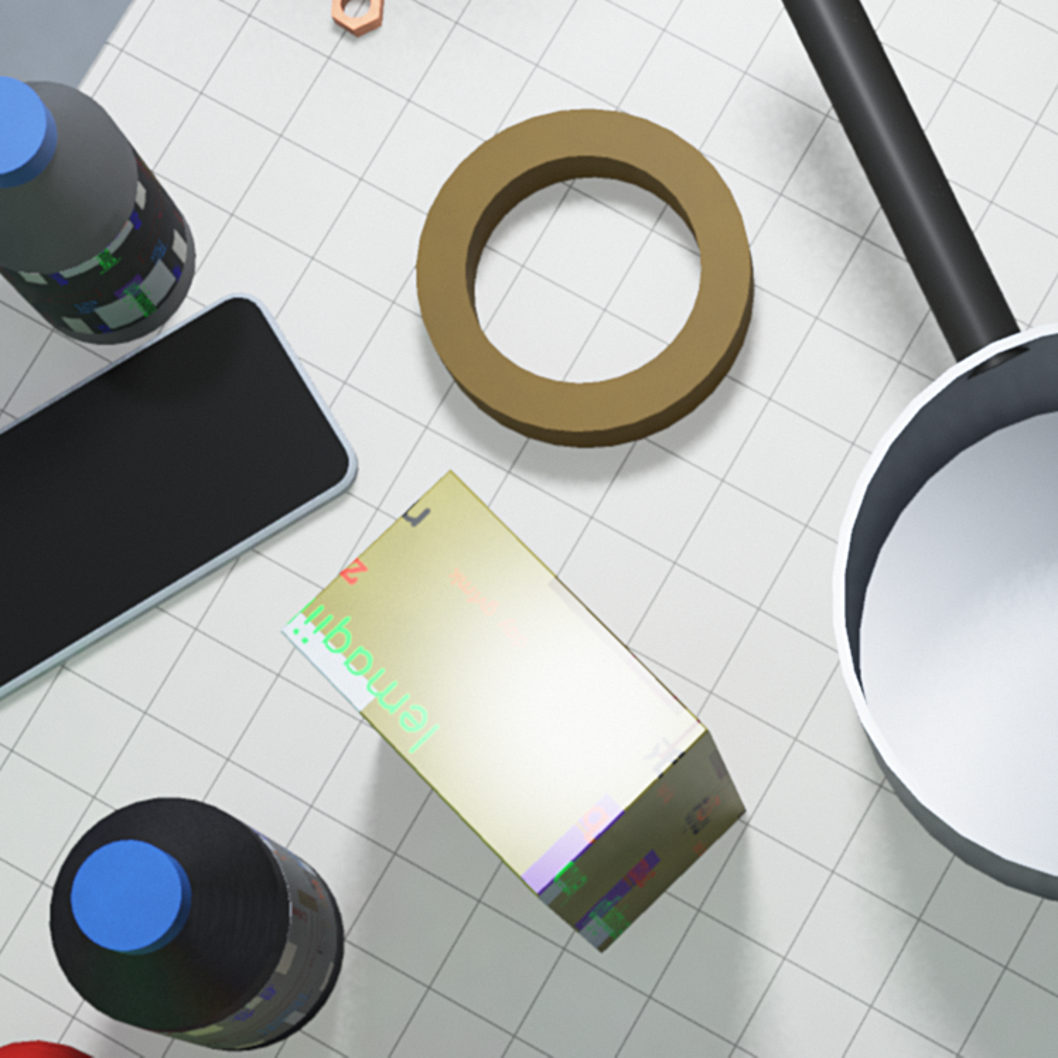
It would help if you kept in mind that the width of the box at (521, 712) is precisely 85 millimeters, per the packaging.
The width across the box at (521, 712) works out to 85 millimeters.
